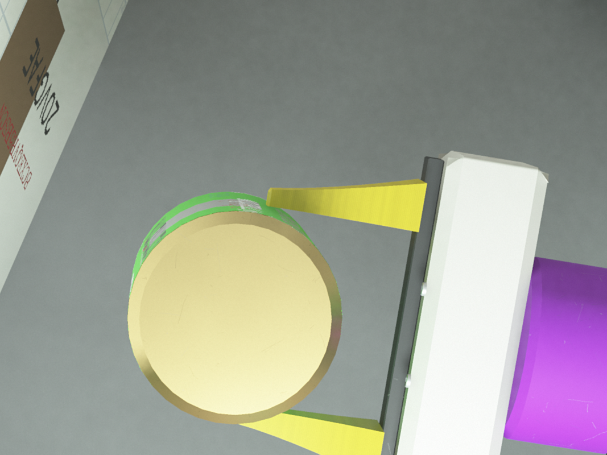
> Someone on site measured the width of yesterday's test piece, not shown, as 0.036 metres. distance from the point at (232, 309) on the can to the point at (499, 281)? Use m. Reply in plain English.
About 0.104 metres.
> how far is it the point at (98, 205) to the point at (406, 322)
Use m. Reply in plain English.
Around 0.272 metres.
